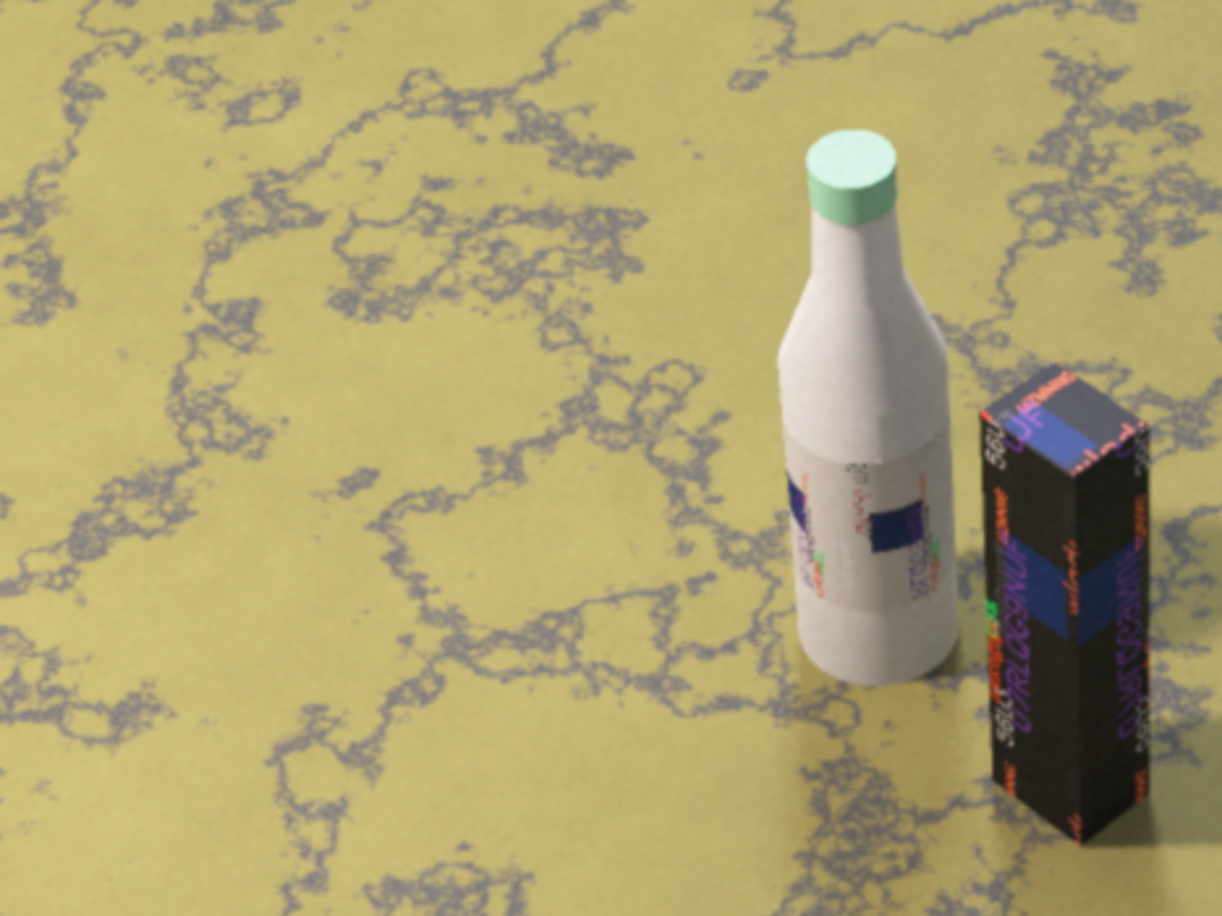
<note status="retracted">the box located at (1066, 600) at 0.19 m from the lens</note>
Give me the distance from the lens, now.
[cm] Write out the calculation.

Actual span ≈ 5.6 cm
Edge pixels: (986, 603), (1146, 602)
Span in pixels = √((1146 - 986)² + (603 - 602)²) = 160 px
Focal length ≈ 4740 px
Depth = focal length · actual span / span in pixels = 4740 · 5.6 / 160 = 165.9 cm
